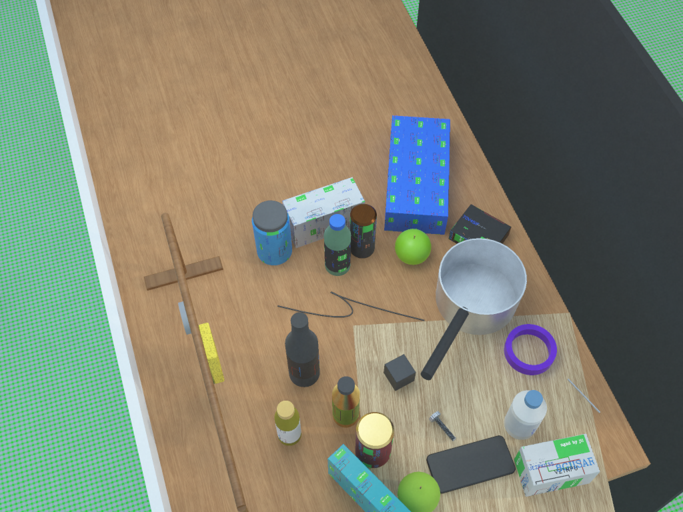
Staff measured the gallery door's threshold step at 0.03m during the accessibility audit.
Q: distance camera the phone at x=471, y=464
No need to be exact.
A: about 1.5m
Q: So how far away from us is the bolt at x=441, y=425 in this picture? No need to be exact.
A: about 1.6m
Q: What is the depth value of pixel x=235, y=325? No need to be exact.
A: about 1.7m
